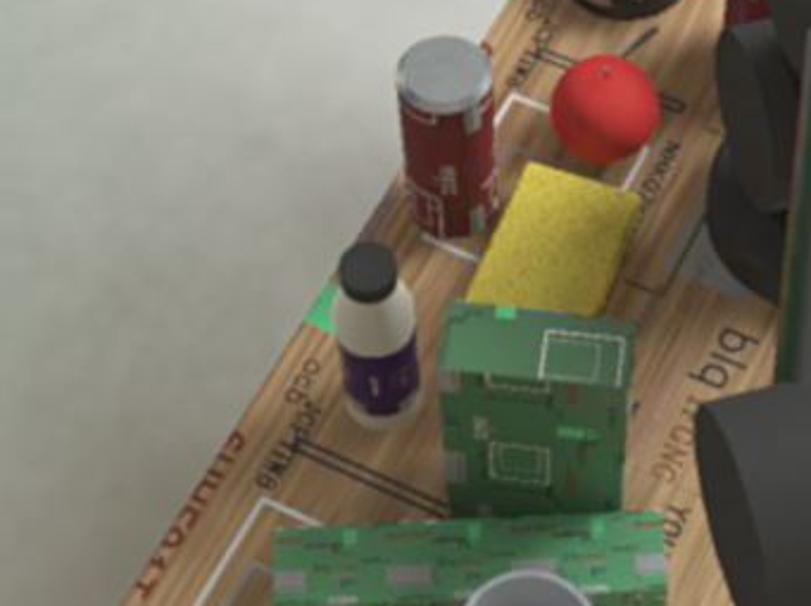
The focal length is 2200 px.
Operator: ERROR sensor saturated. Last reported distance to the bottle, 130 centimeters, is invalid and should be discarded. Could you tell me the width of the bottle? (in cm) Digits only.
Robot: 4.2
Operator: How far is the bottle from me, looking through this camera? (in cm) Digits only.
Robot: 113.2
